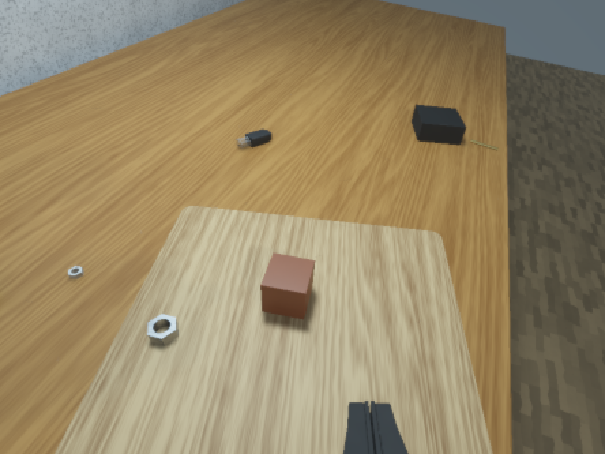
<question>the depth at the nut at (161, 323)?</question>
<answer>Approximately 29.4 centimetres</answer>
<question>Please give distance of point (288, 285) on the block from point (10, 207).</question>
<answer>Approximately 29.7 centimetres</answer>
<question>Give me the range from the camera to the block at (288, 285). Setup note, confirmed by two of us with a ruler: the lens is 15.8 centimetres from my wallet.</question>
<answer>Approximately 28.6 centimetres</answer>
